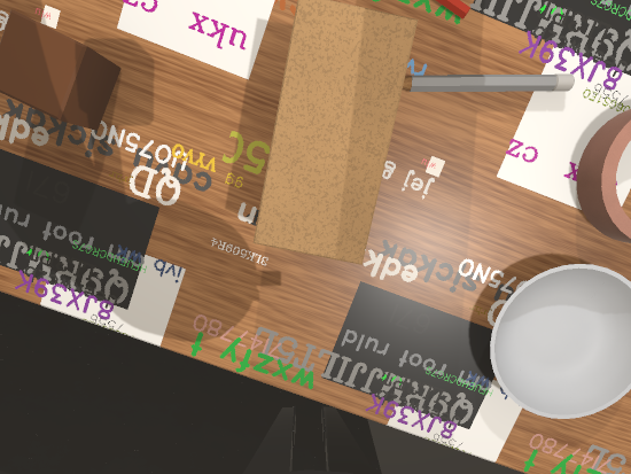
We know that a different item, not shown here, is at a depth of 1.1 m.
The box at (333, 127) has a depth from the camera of 0.197 m.
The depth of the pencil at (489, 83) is 0.263 m.
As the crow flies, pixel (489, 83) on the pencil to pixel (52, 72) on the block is 0.262 m.
